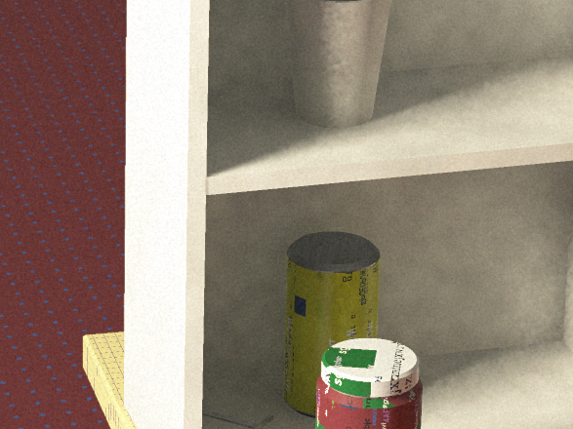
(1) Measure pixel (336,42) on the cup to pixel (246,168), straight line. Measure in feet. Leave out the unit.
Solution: 0.4
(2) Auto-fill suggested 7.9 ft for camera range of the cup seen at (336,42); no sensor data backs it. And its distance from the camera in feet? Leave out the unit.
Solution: 7.8
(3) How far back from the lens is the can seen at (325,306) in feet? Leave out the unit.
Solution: 8.1
